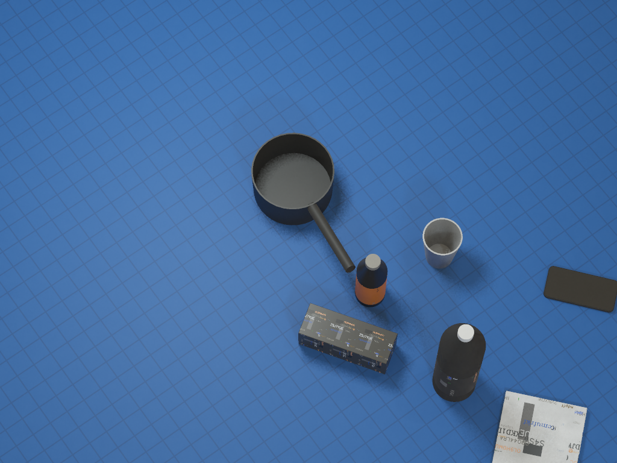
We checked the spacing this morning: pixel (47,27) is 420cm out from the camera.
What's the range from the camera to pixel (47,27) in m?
4.2 m.

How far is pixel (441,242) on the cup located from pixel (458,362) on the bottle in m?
~0.4 m.

